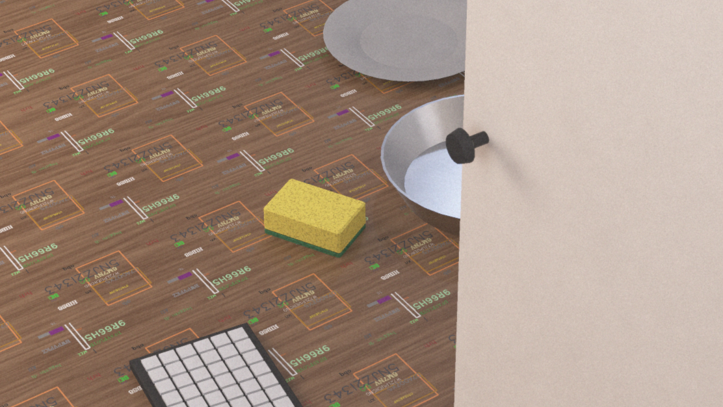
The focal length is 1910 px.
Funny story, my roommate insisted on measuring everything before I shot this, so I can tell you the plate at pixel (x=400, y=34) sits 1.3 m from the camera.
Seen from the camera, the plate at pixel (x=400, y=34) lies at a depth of 1.3 m.
